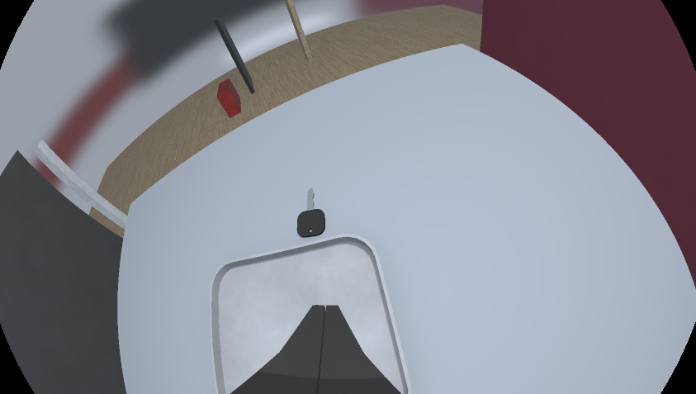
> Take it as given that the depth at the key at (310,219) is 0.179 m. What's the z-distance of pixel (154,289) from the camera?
Roughly 0.172 m.
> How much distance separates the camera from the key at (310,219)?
0.179 m.
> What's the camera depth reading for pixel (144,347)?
Roughly 0.136 m.
